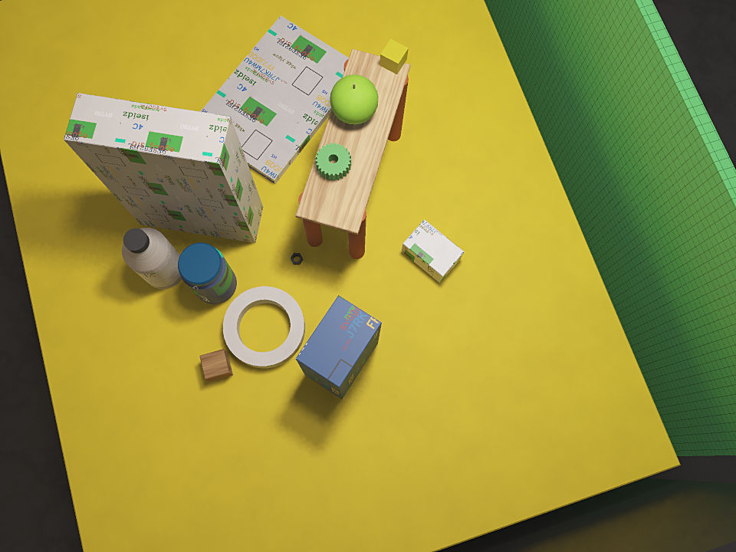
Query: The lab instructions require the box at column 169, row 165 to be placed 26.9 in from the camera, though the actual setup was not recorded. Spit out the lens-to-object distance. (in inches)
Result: 31.3 in
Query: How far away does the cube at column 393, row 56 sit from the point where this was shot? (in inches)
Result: 35.8 in
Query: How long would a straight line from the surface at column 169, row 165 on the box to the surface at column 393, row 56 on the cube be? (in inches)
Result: 12.9 in
